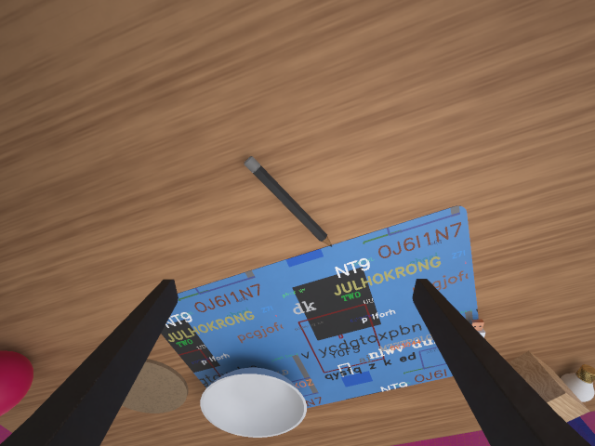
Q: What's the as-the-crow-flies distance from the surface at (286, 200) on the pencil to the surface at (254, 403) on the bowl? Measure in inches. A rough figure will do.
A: Around 11 in.
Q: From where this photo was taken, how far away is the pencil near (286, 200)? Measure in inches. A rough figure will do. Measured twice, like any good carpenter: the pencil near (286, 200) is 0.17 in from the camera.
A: That 0.17 in doesn't fit this picture. I'd estimate 9 in.
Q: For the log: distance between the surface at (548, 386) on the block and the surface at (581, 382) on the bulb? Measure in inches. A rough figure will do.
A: Around 3 in.
